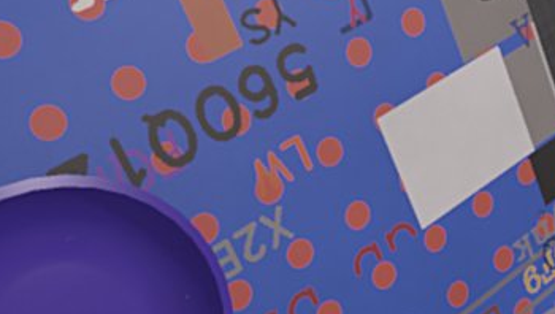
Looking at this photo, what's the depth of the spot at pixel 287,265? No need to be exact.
Approximately 8 in.
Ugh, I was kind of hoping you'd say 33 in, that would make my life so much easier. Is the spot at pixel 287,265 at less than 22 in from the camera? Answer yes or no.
Yes.
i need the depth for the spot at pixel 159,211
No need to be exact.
Approximately 6 in.
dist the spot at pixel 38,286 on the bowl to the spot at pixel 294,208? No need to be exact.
Approximately 3 in.
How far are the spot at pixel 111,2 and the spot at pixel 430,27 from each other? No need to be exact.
Approximately 5 in.
